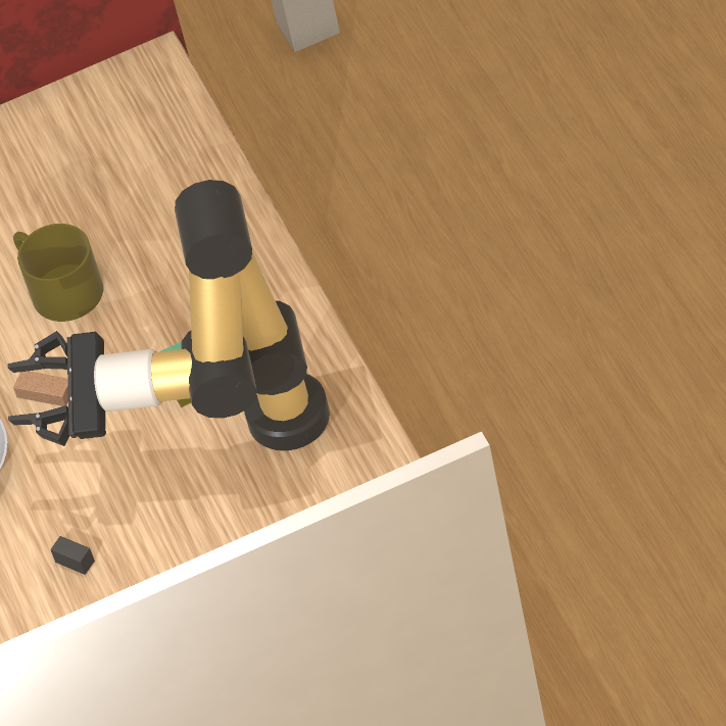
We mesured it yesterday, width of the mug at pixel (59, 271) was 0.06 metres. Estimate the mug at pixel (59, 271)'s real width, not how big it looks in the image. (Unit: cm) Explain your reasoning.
True span ~ 6.0 cm (your figure)
There's nothing to calculate: the width is 6.0 cm.
